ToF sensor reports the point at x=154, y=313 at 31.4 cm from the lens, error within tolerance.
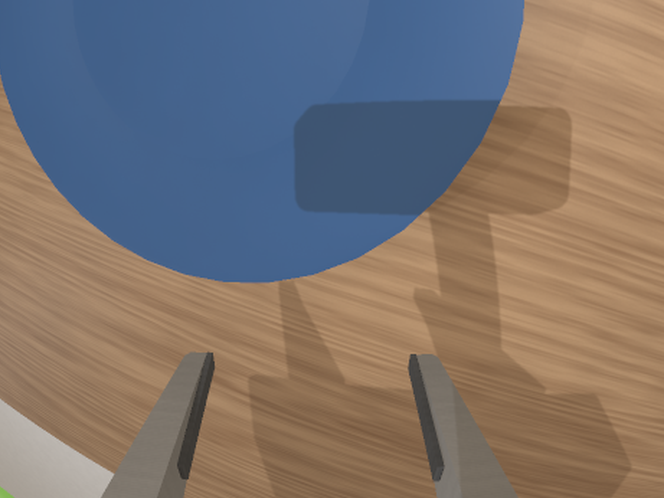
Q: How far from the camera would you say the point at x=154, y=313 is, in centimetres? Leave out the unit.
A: 31.4
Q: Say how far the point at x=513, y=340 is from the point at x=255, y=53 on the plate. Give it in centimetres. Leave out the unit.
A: 19.7
